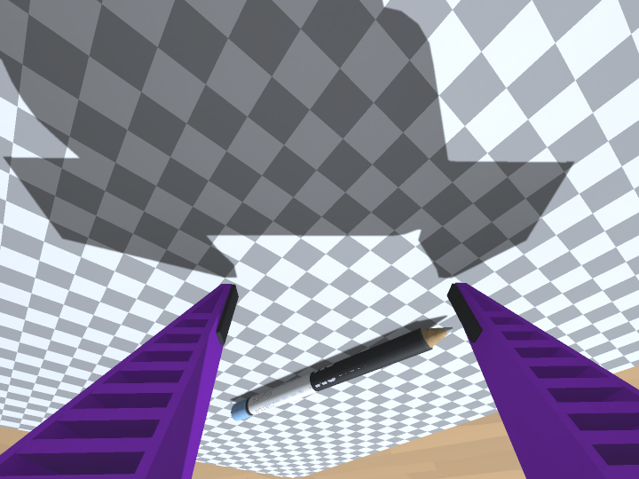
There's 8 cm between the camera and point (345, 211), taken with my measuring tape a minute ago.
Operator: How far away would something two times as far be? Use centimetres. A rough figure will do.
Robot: 16 cm
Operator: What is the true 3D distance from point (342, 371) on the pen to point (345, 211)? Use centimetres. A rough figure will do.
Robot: 8 cm
